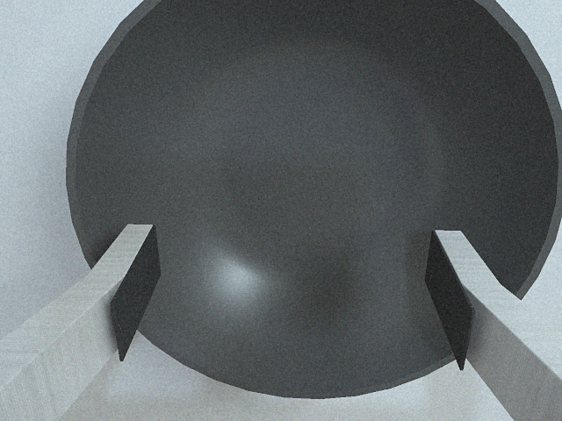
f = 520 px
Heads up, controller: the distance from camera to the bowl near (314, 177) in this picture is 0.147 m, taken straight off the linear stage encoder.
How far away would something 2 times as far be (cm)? 29.4 cm.
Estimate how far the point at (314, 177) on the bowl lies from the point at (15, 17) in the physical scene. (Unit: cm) ~9 cm.
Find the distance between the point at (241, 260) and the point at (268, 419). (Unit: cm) ~7.1 cm.
